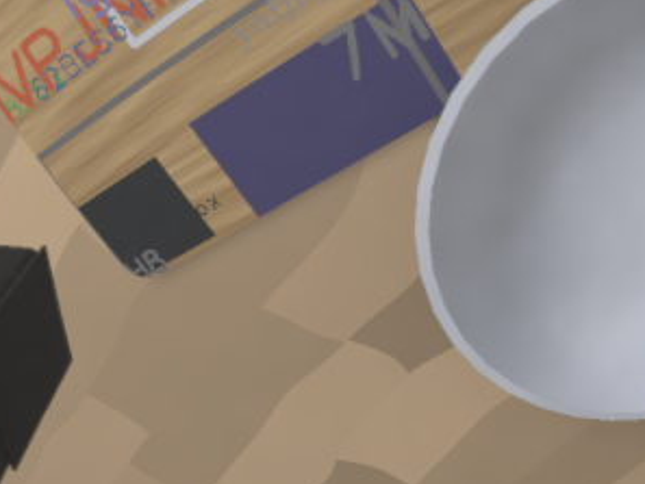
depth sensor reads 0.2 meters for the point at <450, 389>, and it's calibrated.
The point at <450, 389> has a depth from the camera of 0.2 meters.
